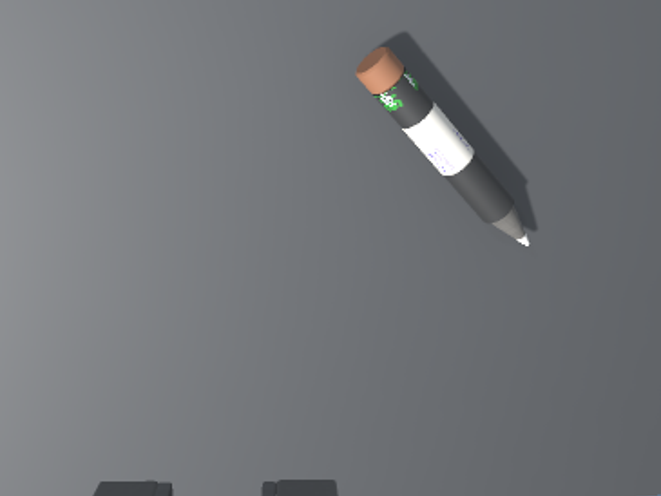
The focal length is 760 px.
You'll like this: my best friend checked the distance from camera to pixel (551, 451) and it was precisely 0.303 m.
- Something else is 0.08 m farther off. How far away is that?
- 0.383 m.
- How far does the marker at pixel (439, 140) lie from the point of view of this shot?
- 0.224 m.
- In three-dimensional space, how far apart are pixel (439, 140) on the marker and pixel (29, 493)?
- 0.177 m.
